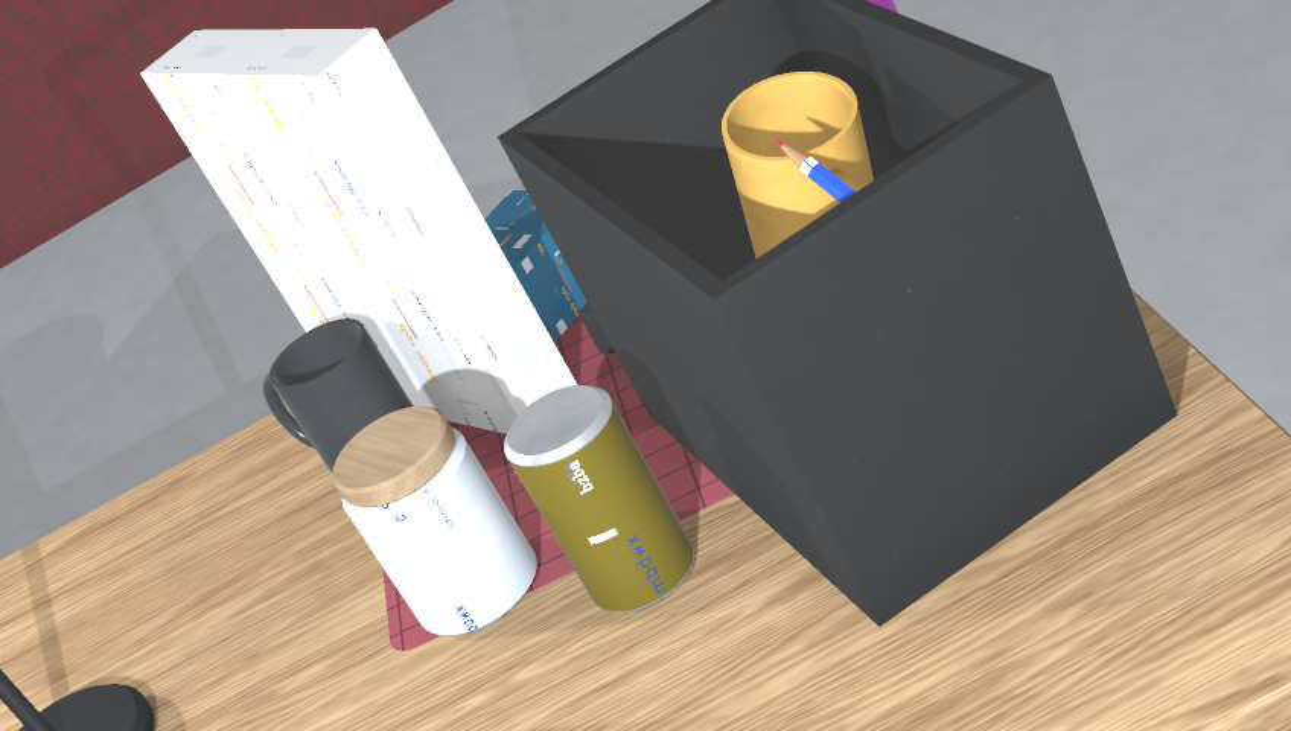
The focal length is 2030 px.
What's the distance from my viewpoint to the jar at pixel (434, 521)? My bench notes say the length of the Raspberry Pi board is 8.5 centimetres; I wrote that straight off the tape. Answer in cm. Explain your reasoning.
Actual size ≈ 13.7 cm
Edges: (370, 423), (500, 617)
Size in the image = √((500 − 370)² + (617 − 423)²) = 234 px
Distance from the camera = focal length × actual size / size in the image = 2030 × 13.7 / 234 = 118.9 cm
